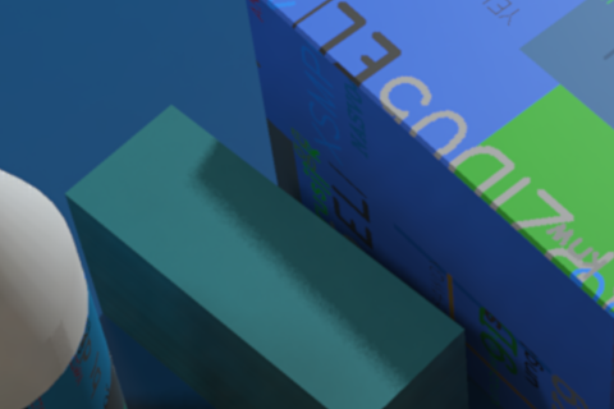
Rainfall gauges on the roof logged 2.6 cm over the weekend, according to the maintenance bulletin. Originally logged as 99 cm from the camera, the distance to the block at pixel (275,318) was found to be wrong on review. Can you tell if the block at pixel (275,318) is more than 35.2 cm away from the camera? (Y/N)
Y
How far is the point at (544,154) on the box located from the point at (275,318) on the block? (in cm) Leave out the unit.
6.8
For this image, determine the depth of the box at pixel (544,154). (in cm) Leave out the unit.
43.7
